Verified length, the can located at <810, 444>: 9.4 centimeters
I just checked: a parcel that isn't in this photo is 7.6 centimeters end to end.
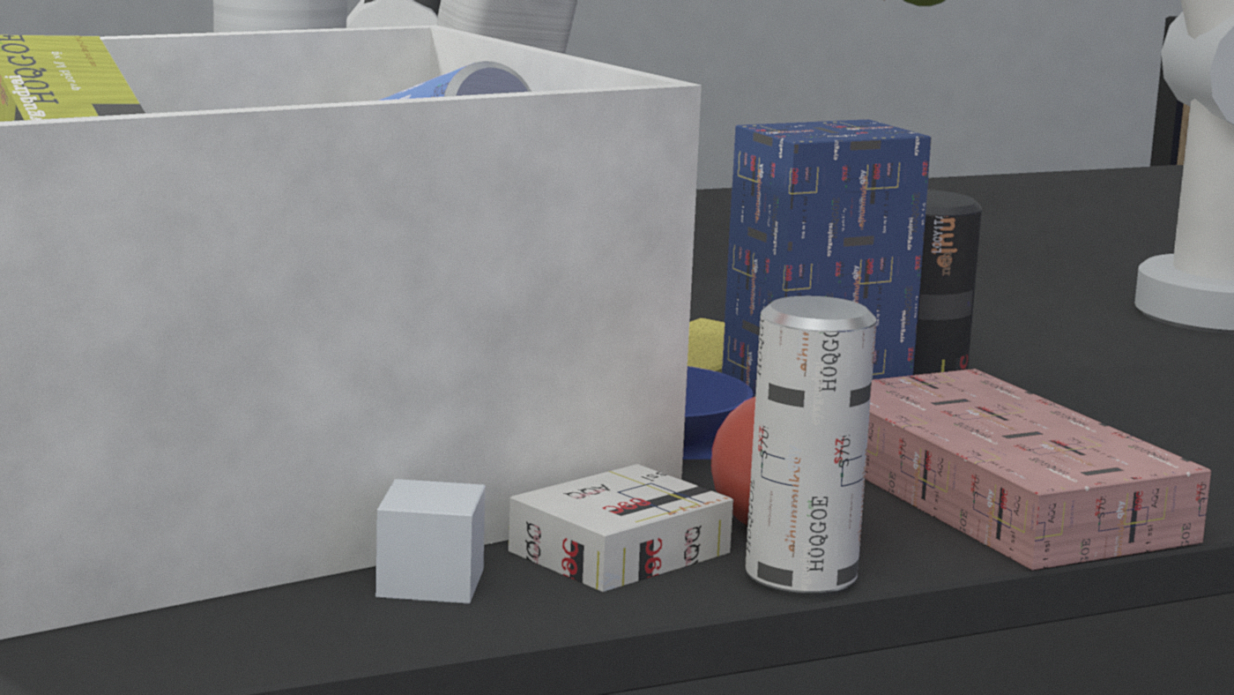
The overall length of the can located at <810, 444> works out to 9.4 centimeters.
